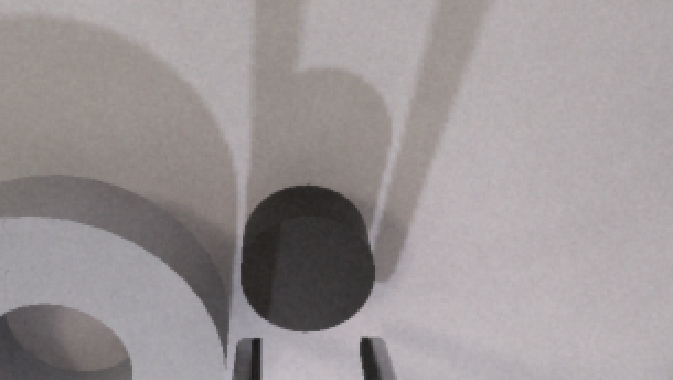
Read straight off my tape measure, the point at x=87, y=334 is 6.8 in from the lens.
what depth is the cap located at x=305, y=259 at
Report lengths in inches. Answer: Around 6 in
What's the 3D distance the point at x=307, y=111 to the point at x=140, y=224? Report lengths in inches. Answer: Around 1.6 in
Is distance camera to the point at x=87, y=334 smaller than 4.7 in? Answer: No
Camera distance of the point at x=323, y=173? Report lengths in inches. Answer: Around 6.3 in
